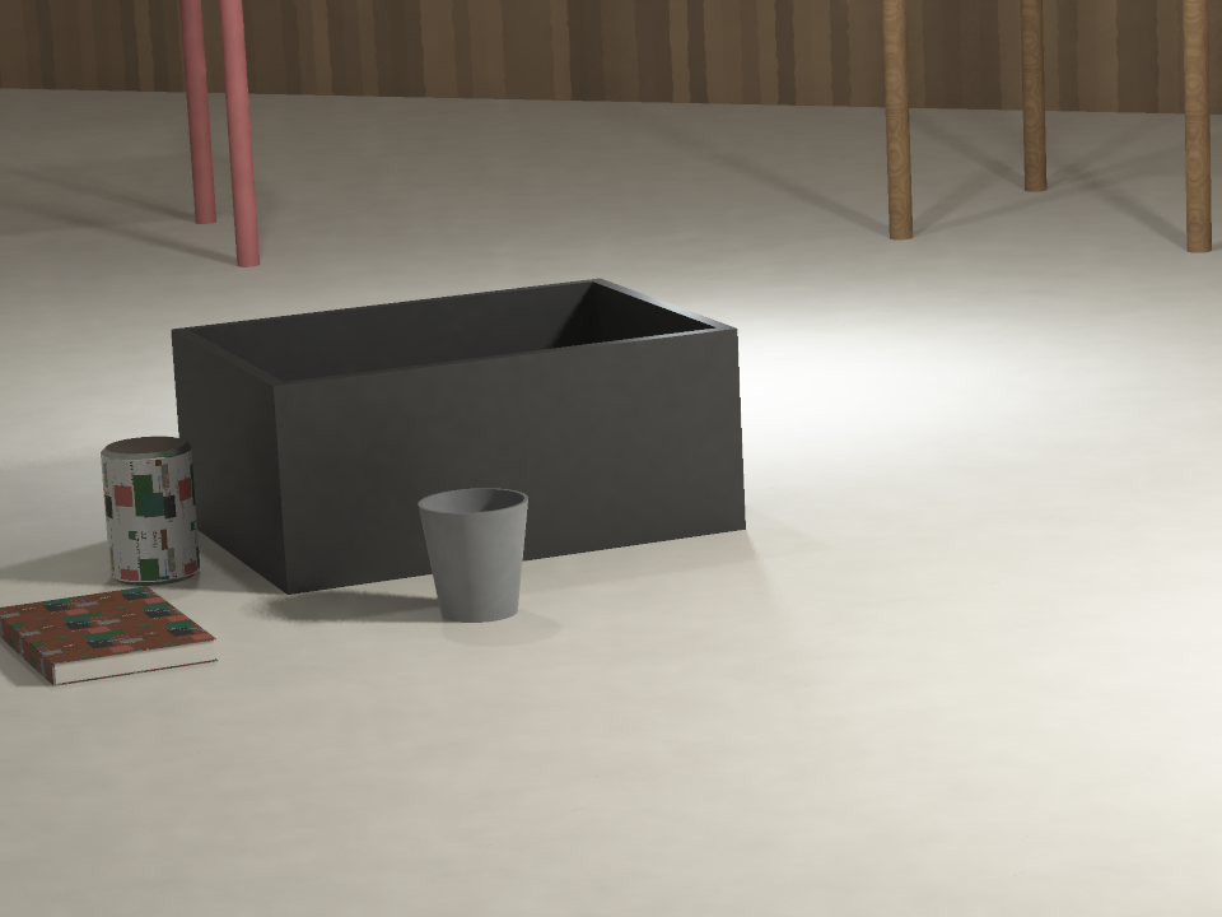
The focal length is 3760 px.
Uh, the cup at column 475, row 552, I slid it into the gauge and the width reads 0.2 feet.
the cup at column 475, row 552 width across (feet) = 0.2
